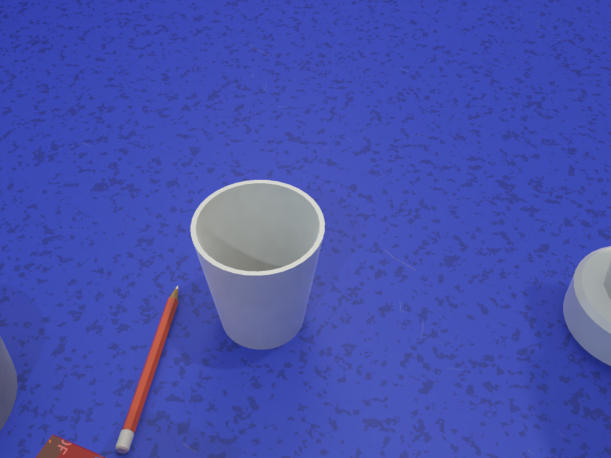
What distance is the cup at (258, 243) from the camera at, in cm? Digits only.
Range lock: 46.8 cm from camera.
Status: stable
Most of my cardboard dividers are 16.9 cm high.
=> 46.8
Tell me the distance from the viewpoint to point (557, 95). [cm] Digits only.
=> 64.3
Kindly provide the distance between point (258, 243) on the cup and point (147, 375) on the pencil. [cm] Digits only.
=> 10.3
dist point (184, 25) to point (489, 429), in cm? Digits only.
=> 47.9
